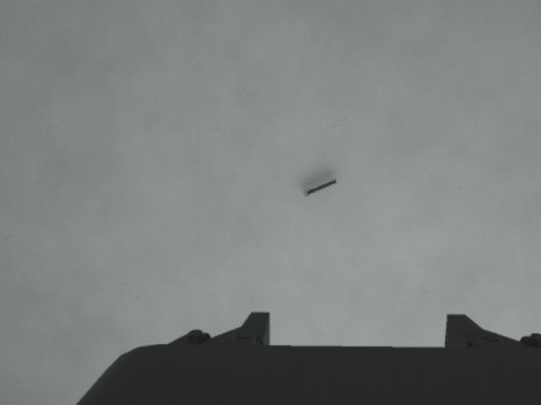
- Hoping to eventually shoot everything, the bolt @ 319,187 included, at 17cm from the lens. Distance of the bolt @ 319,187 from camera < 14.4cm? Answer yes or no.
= no
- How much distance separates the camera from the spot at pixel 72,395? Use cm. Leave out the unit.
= 26.2
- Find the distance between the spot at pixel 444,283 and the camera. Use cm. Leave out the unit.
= 22.6
